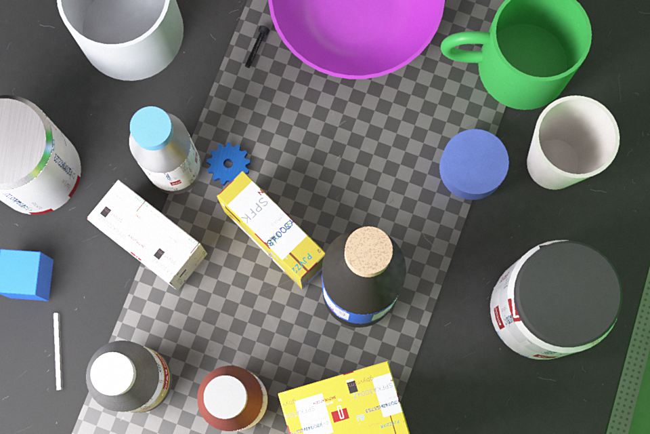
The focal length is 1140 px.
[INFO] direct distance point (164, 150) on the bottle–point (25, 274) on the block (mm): 163
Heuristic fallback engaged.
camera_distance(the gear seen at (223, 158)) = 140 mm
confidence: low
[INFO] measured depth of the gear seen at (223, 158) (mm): 960
